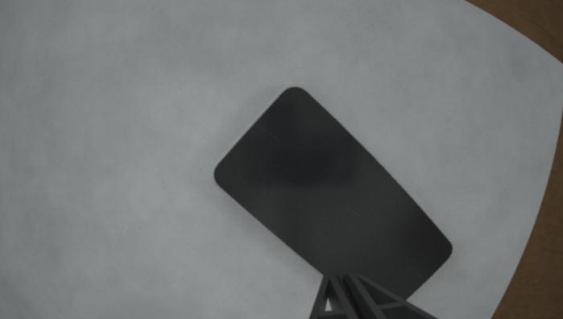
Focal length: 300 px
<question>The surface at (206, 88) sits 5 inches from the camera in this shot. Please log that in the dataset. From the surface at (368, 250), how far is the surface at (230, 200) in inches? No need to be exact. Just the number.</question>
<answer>3</answer>
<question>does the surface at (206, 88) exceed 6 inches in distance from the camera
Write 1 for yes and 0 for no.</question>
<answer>0</answer>
